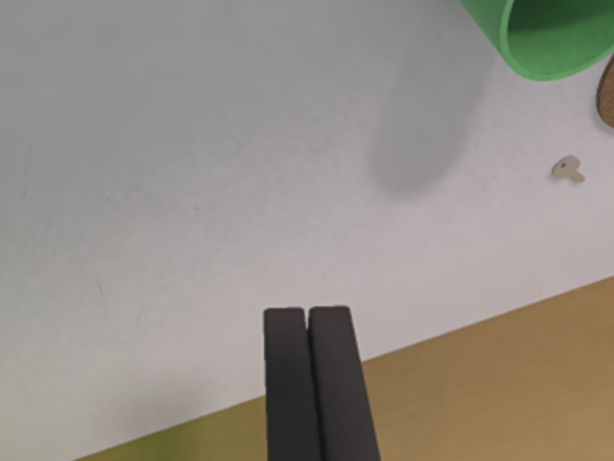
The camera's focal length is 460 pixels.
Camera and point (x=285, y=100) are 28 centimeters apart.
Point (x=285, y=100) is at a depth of 28 centimeters.
